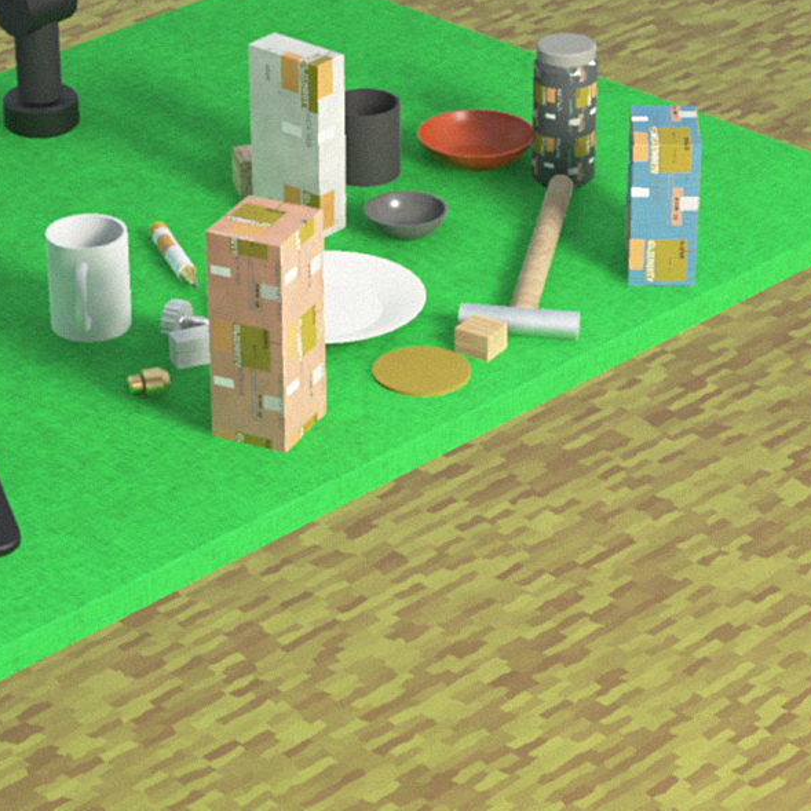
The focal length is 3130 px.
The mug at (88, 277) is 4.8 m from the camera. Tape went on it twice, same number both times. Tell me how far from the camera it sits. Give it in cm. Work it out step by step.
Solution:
Distance ≈ 480.0 cm (your figure)
So the depth is 480.0 cm.
